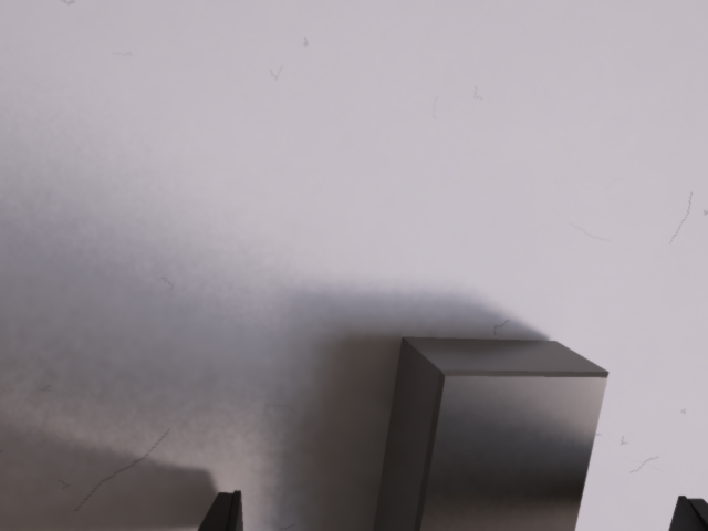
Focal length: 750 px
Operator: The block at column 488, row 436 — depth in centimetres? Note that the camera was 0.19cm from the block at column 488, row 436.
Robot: It looks closer to 11.8cm, so I'd double-check that 0.19cm.
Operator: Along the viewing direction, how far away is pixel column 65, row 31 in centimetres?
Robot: 10cm
